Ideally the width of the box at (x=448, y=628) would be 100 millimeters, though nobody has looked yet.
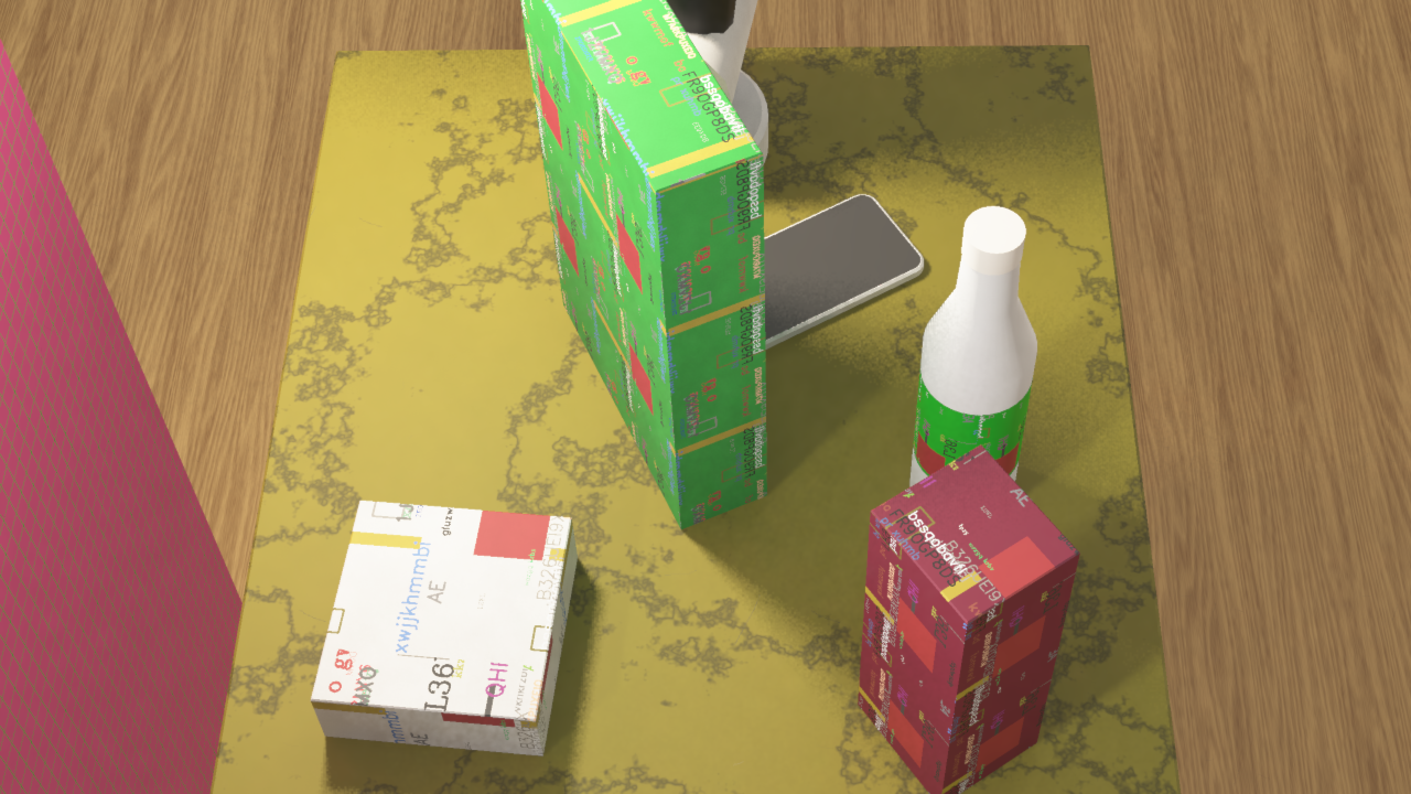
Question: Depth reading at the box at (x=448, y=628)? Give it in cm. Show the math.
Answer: Physical size ≈ 12.5 cm
Endpoints: (332, 616), (562, 637)
Size in the image = √((562 - 332)² + (637 - 616)²) = 231 px
Focal length ≈ 2070 px
Distance = focal length × physical size / size in the image = 2070 × 12.5 / 231 = 112.0 cm
